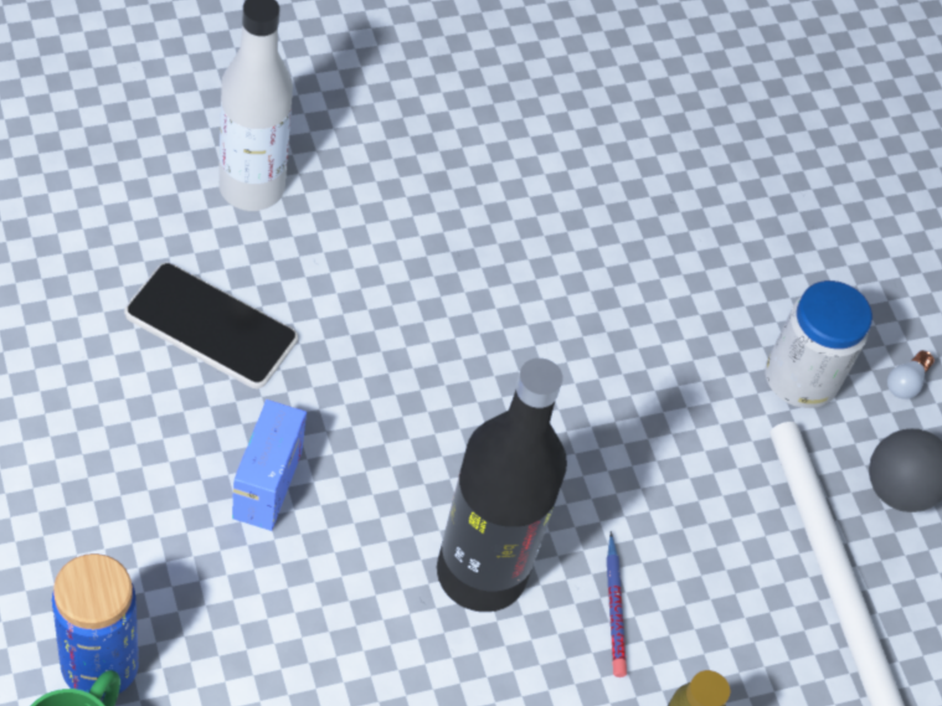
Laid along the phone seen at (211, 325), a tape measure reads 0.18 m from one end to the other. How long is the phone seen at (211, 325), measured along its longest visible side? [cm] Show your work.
Actual span = 18.0 cm (as stated)
Answer: 18.0 cm
